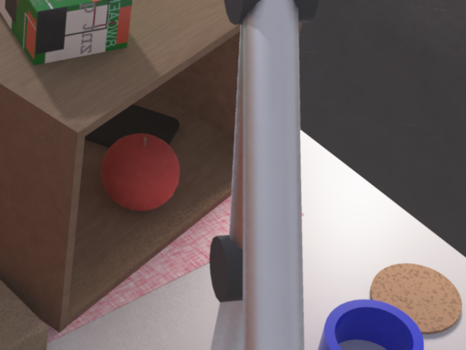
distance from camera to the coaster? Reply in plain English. I'd say 4.7 ft.
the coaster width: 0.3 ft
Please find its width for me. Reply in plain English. 0.3 ft
